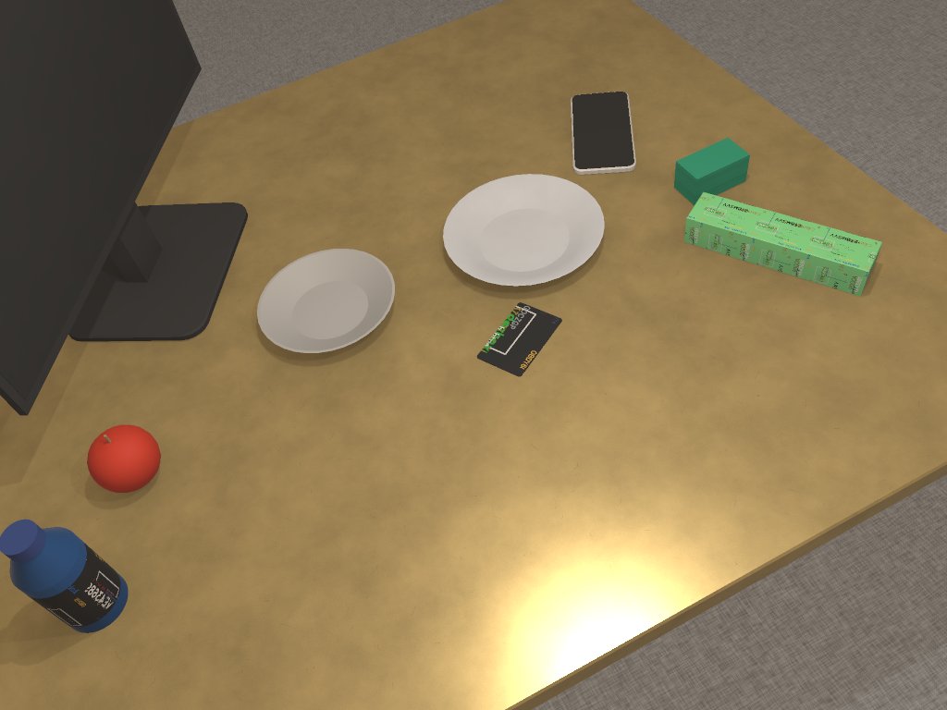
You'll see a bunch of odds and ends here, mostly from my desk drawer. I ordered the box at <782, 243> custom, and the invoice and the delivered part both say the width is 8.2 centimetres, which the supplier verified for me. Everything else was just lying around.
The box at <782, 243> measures 8.2 centimetres across.
